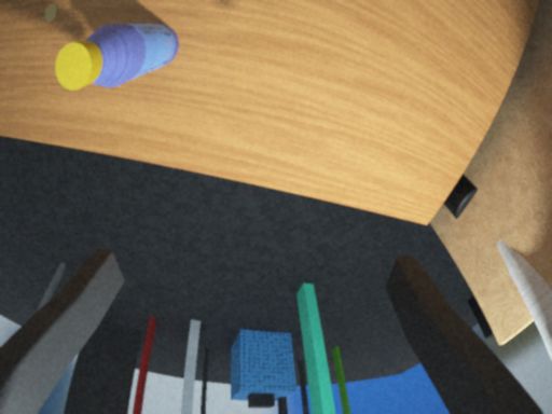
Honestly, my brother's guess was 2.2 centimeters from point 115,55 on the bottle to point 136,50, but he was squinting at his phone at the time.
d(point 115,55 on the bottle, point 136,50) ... 1.9 centimeters.
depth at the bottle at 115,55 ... 12.3 centimeters.
